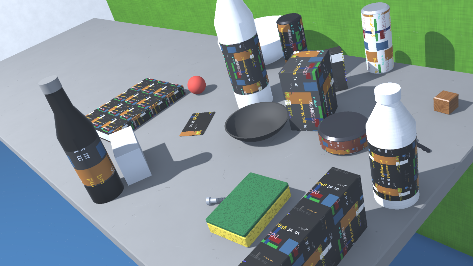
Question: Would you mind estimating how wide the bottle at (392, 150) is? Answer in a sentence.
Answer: In reality, the bottle at (392, 150) is 5.8 cm wide.

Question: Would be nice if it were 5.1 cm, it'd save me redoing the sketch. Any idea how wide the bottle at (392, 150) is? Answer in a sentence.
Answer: Edge to edge, the bottle at (392, 150) spans 5.8 cm.

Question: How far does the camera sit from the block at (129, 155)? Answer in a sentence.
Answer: Seen from the camera, the block at (129, 155) lies at a depth of 77.6 cm.

